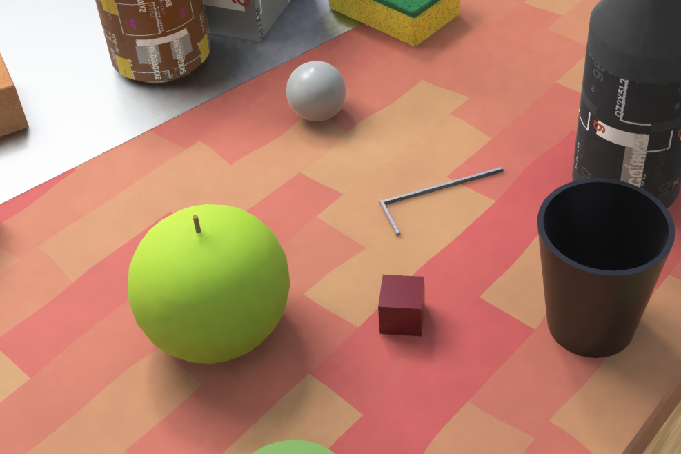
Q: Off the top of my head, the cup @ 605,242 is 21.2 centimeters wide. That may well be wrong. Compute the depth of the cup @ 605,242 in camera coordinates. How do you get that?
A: True size ≈ 6.0 cm
Edges: (539, 241), (652, 290)
Apparent size = √((652 - 539)² + (290 - 241)²) = 123 px
Focal length ≈ 1020 px
Depth = focal length × true size / apparent size = 1020 × 6.0 / 123 = 49.8 cm
